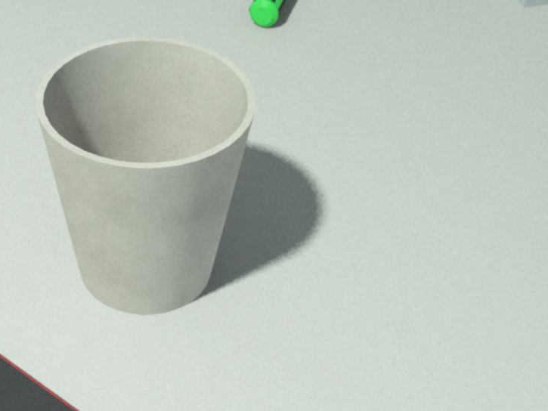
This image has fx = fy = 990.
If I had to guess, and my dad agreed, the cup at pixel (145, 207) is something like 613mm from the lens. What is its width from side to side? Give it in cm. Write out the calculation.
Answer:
Distance: about 39.4 cm
Opposite edges: (60, 197), (244, 147)
Size in pixels = sqrt((244 - 60)^2 + (197 - 147)^2) = 191 px
Physical size = distance * size in pixels / focal length = 39.4 * 191 / 990 = 7.6 cm
